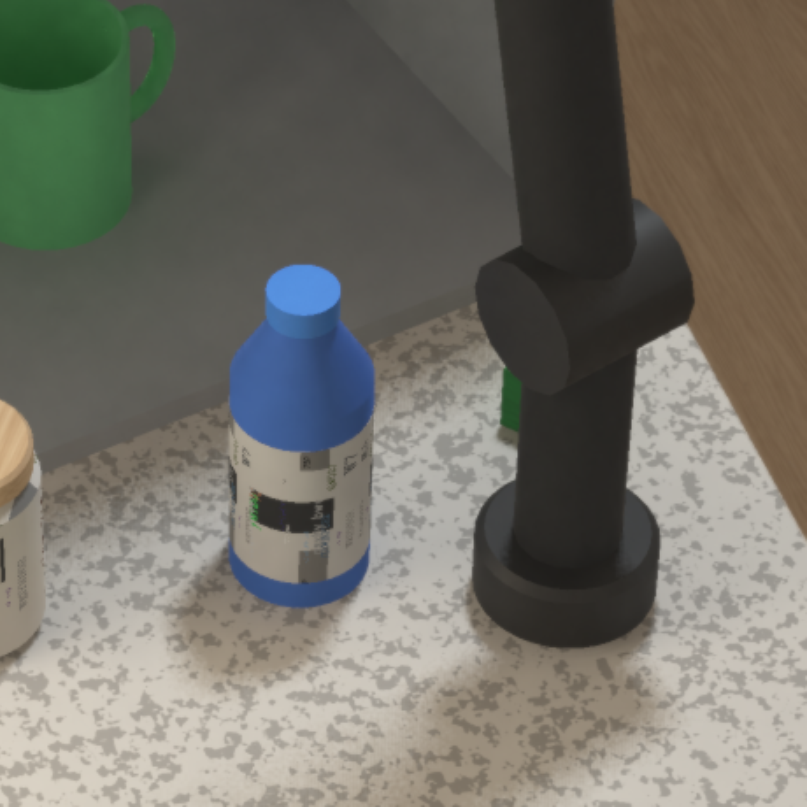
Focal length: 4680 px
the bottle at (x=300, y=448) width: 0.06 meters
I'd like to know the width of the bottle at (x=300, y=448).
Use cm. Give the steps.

Actual span: about 6.0 cm (your figure)
Answer: 6.0 cm
